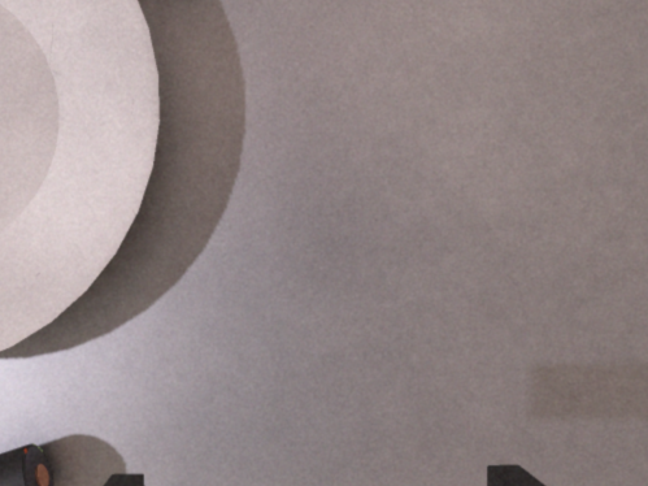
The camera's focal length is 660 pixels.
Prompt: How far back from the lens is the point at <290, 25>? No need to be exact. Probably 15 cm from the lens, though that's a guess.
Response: Around 21 cm.

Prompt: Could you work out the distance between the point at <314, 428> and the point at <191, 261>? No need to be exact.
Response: Straight line: 7 cm.

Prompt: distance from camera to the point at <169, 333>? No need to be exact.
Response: The depth is 21 cm.

